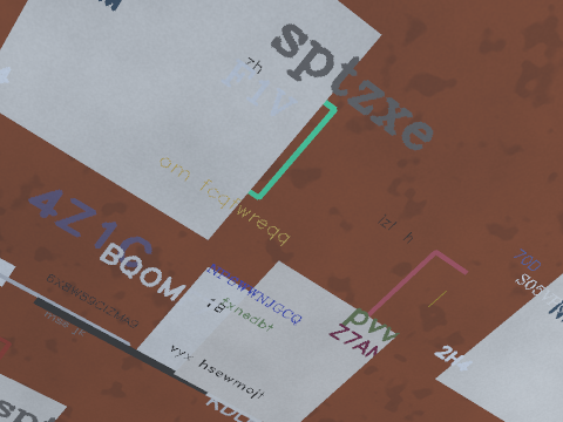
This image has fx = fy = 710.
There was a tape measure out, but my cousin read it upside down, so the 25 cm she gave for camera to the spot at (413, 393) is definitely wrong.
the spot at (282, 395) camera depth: 24.5 cm
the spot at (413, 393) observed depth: 24.4 cm
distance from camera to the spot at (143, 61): 18.3 cm
